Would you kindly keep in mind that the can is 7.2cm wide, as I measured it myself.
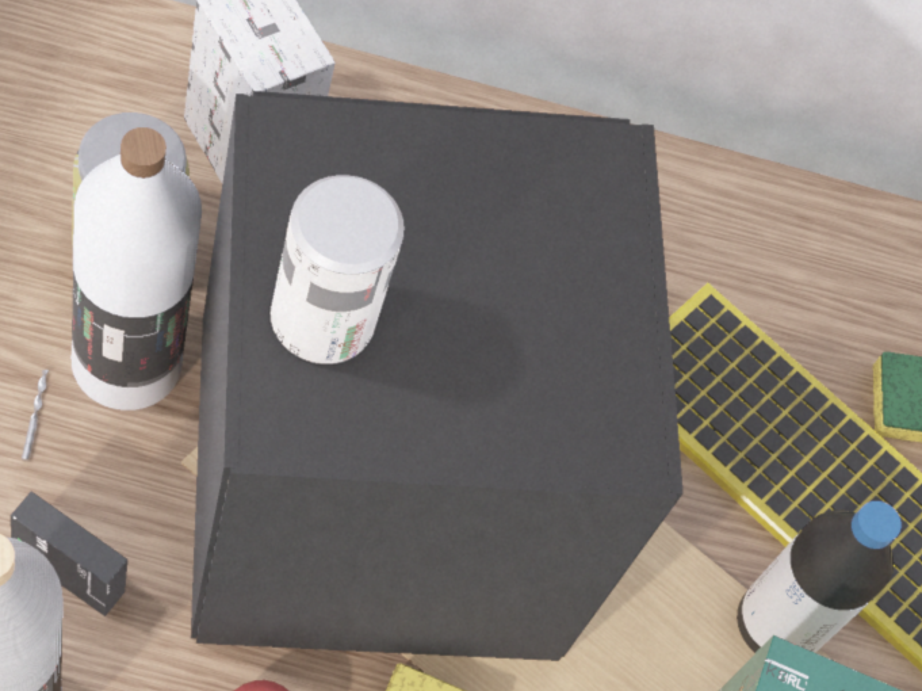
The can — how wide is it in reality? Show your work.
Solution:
Actual span = 7.2 cm (from the question)
There's nothing to calculate: the width is 7.2 cm.
